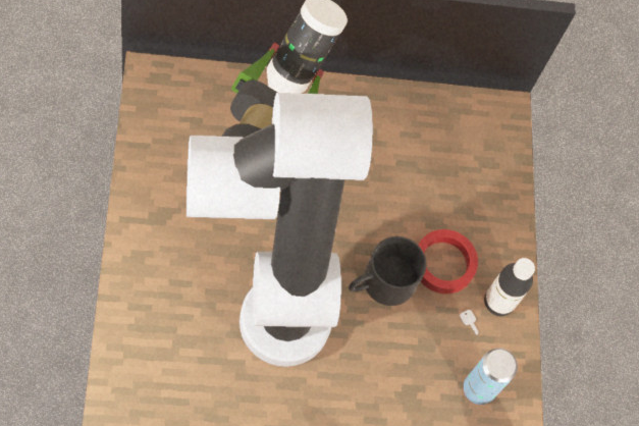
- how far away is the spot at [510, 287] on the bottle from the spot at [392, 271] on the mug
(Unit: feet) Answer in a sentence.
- The distance is about 0.7 feet.
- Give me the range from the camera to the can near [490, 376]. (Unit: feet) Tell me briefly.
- Roughly 6.2 feet.
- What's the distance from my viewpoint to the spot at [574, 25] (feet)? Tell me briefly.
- Maybe 11.1 feet.
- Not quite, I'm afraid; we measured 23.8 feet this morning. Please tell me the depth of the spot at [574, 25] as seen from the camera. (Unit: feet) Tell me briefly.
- Based on your figure, 23.8 feet.
